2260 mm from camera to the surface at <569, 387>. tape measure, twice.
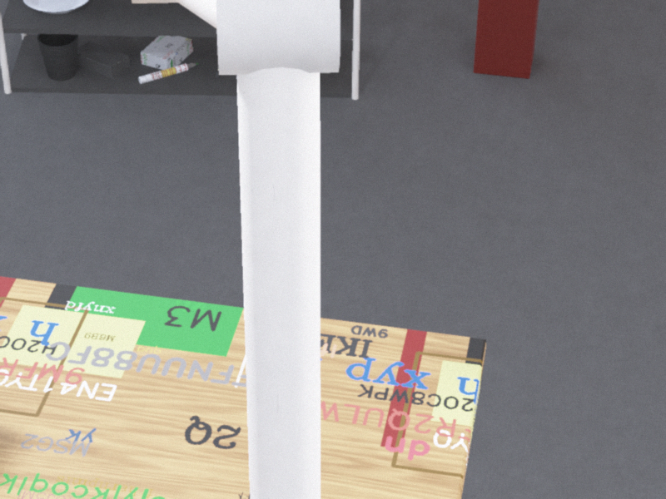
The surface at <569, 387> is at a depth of 2260 mm.
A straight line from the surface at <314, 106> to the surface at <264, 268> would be 78 mm long.
